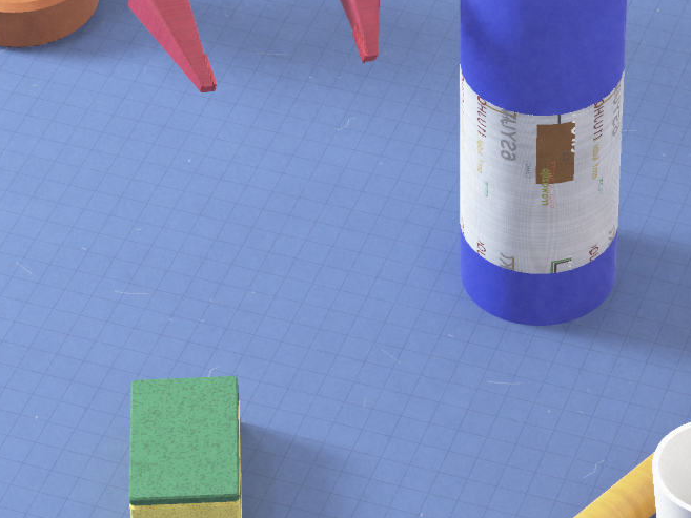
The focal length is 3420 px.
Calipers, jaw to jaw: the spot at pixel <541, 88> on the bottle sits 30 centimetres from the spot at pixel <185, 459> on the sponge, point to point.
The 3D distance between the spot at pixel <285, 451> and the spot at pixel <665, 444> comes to 27 centimetres.
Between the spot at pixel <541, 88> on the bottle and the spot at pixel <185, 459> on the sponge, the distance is 30 centimetres.
